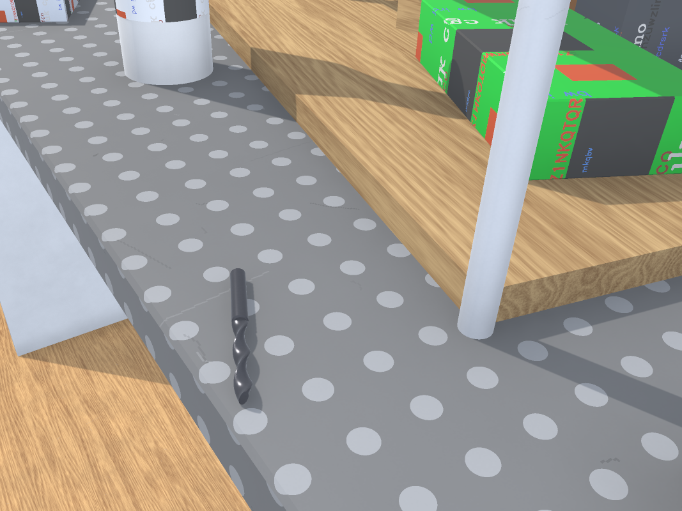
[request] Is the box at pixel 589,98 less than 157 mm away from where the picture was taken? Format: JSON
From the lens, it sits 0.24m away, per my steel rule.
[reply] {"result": false}
